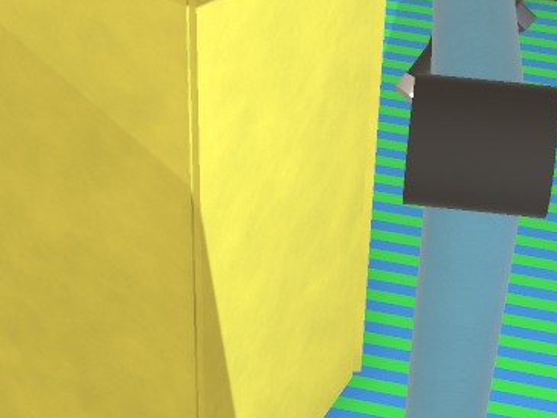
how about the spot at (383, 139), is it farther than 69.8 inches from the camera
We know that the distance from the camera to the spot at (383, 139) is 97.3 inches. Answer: Yep
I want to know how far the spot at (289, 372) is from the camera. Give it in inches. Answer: The spot at (289, 372) is at a depth of 74.6 inches.
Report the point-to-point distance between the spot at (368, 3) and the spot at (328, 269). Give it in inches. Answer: The straight-line distance between the spot at (368, 3) and the spot at (328, 269) is 13 inches.
